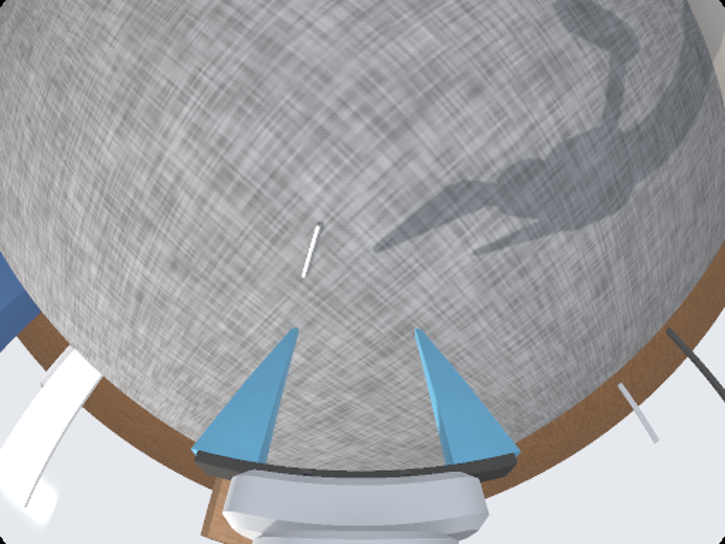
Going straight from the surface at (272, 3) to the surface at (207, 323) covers 30.6 cm.
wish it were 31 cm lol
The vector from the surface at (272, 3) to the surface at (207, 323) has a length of 30.6 cm.
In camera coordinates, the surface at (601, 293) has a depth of 25.3 cm.
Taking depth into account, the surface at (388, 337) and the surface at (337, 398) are 11.7 cm apart.
